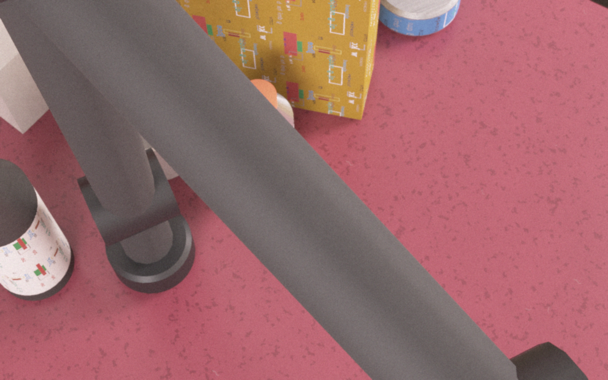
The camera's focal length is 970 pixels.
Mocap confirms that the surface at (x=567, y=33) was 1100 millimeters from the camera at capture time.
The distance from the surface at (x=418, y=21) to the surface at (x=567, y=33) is 176 millimeters.
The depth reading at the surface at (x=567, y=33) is 1100 millimeters.
